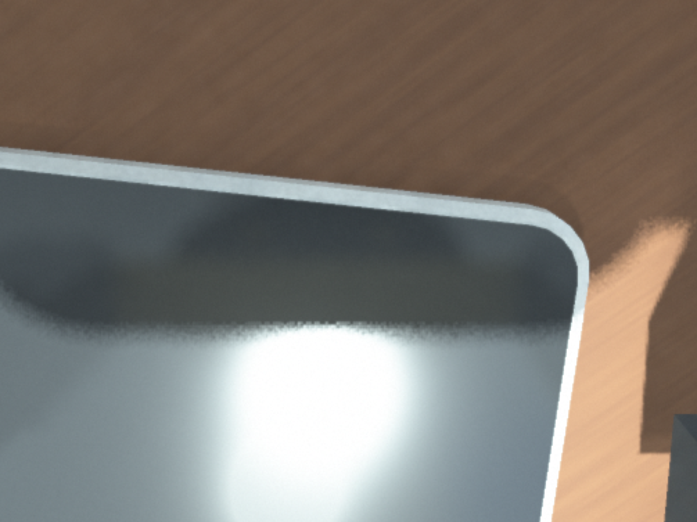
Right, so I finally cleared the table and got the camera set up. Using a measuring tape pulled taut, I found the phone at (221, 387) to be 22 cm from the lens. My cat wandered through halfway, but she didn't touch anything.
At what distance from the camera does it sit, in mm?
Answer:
220 mm
